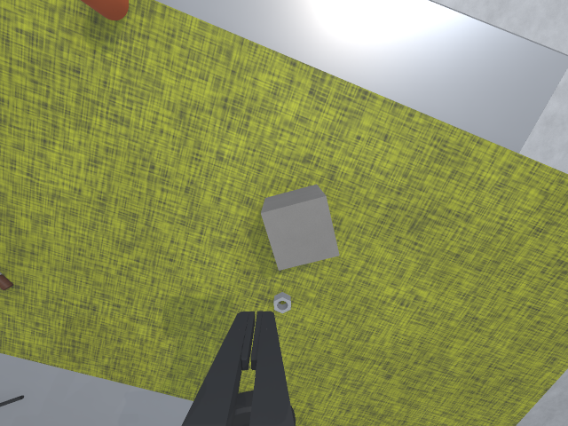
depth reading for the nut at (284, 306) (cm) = 23.3
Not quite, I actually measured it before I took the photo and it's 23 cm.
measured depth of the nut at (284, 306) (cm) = 23
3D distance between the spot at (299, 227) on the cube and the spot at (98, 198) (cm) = 17.3
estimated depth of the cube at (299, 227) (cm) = 16.3
